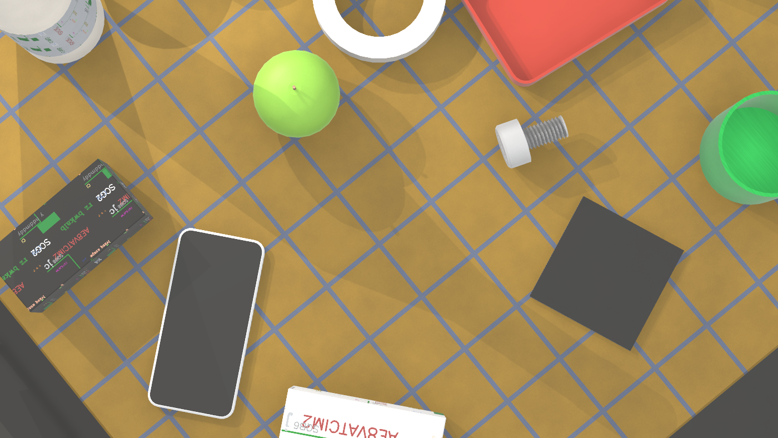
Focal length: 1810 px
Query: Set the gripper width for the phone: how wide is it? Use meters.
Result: 0.07m
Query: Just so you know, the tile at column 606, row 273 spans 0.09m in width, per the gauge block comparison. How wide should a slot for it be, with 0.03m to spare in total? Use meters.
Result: 0.12m
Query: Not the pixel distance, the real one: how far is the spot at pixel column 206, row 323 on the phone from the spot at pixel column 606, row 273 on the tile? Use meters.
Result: 0.32m
